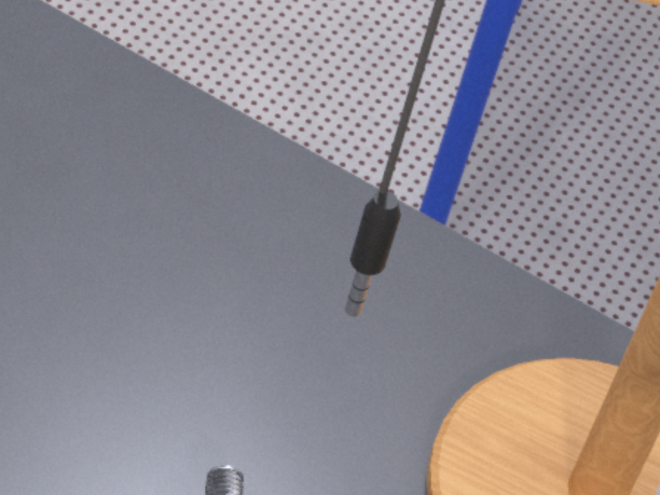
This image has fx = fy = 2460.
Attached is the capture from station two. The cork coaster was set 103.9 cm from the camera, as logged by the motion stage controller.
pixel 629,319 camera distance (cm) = 234.9
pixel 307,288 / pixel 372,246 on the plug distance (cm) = 24.7
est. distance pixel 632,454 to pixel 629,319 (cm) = 133.4
